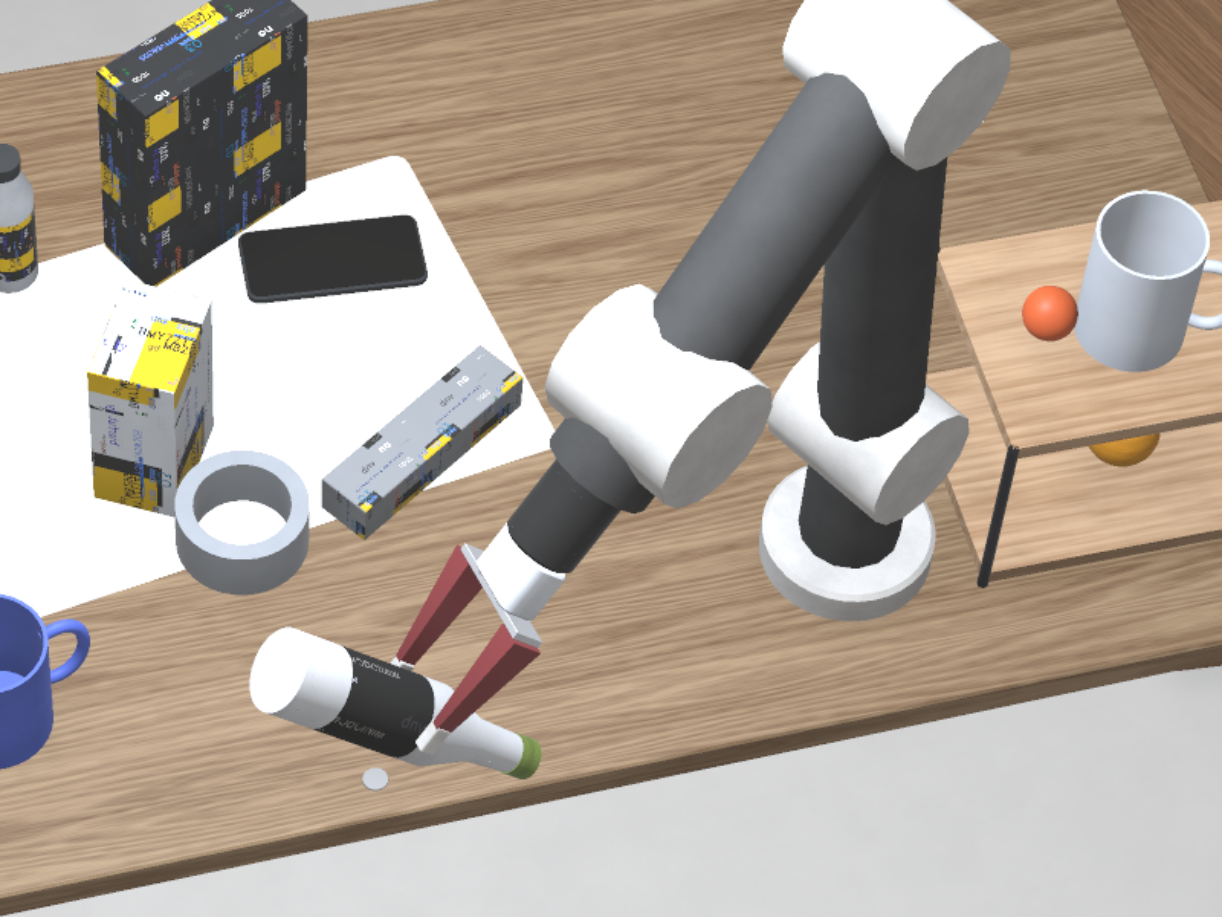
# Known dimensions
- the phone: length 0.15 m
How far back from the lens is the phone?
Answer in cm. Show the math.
Physical span ≈ 15.0 cm (given)
Edges: (244, 268), (421, 249)
Span in the image = √((421 - 244)² + (268 - 249)²) = 178 px
Focal length ≈ 4370 px
Distance = focal length × physical span / span in the image = 4370 × 15.0 / 178 = 368.3 cm
